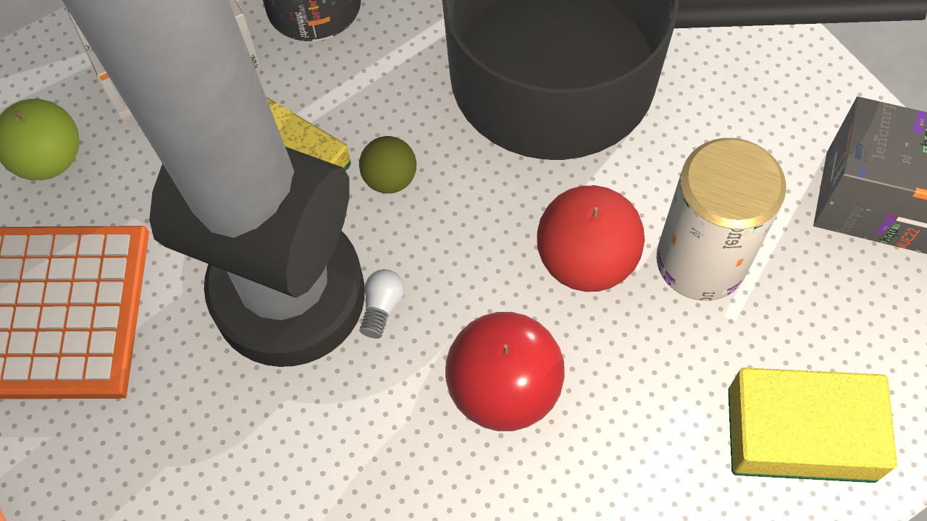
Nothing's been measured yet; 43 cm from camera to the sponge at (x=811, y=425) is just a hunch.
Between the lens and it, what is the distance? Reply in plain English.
Depth: 70.8 cm.
